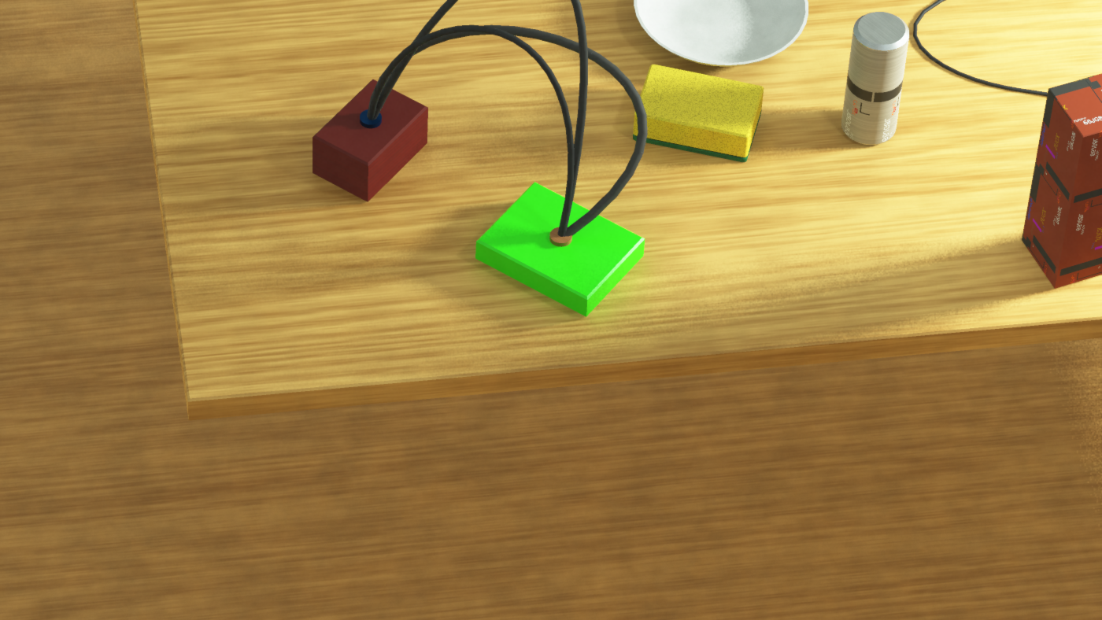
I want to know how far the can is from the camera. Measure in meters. 4.1 m.
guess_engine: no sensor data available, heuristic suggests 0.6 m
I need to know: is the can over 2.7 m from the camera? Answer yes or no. Yes.
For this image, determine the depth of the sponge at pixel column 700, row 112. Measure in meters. 4.1 m.
